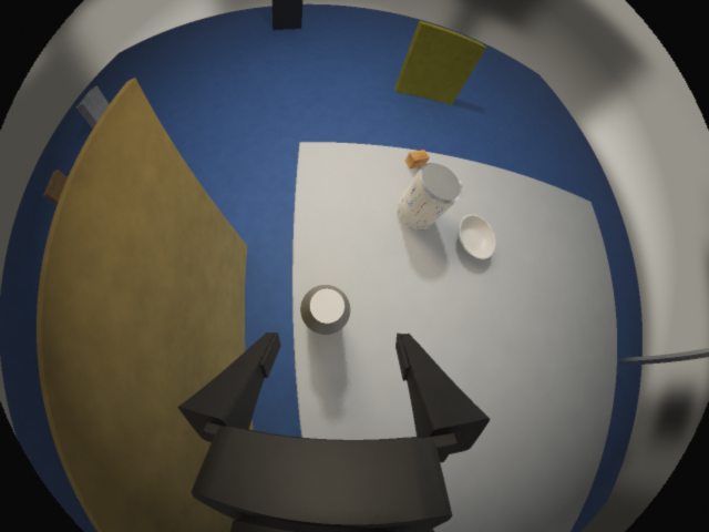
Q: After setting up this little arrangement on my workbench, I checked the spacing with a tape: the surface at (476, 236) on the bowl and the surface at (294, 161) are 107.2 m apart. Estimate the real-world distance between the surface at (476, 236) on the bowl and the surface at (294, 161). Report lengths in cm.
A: That 107.2 m doesn't fit this picture. I'd estimate 107.2 cm.
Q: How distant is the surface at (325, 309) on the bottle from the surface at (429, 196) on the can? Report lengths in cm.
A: 22 cm
